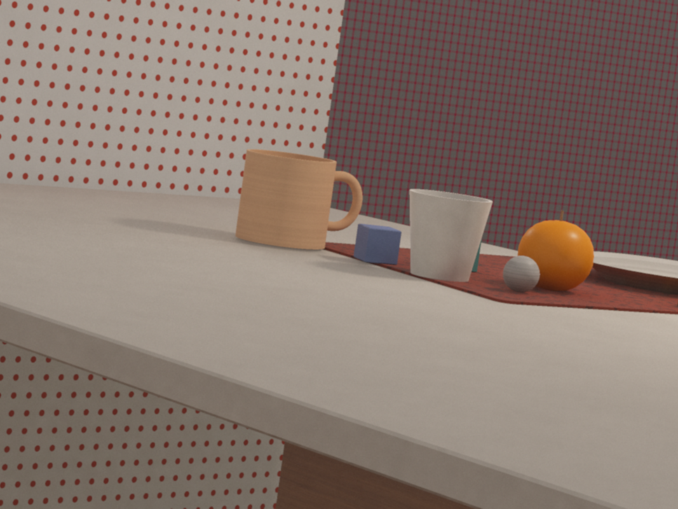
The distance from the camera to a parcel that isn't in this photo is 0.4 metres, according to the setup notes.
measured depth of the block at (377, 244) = 2.2 metres.
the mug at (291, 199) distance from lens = 2.2 metres.
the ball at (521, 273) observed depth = 2.1 metres.
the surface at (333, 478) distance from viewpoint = 5.3 metres.
